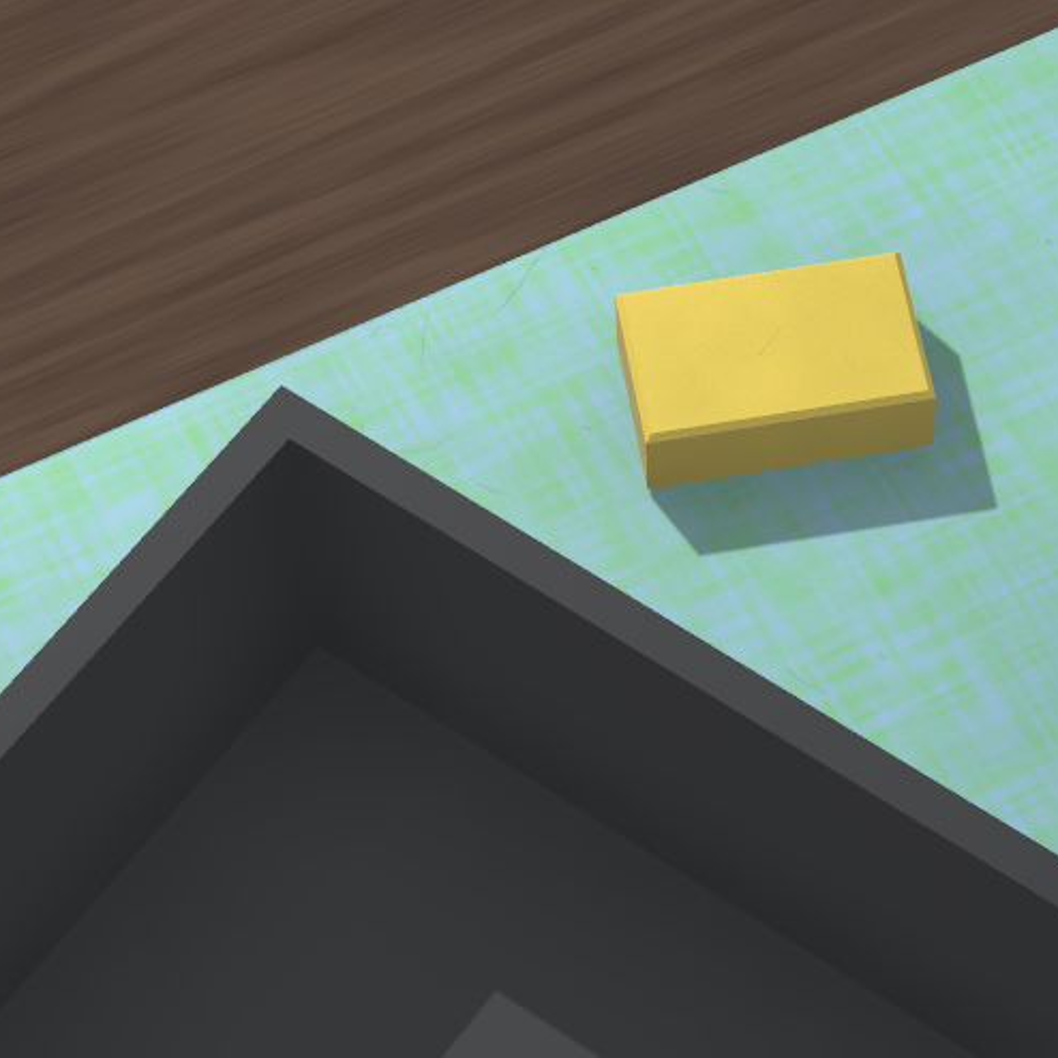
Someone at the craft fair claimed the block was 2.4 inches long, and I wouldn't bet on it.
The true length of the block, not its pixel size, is 2.3 inches.
